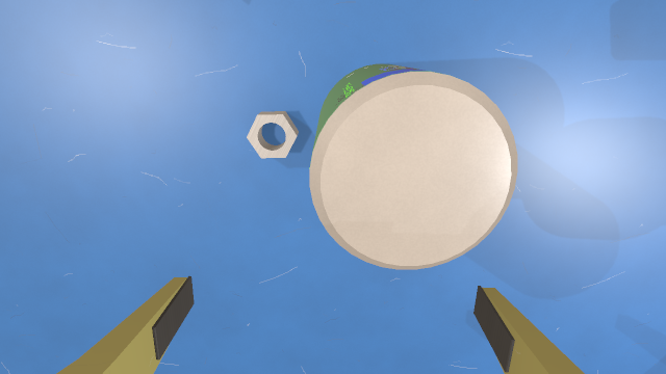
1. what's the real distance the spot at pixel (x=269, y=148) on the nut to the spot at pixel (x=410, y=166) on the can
4.8 inches
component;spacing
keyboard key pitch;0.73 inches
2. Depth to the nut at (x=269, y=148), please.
9.2 inches
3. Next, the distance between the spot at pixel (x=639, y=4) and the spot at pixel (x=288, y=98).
8 inches
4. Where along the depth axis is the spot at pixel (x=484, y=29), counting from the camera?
8.7 inches
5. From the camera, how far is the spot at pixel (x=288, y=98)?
9.2 inches
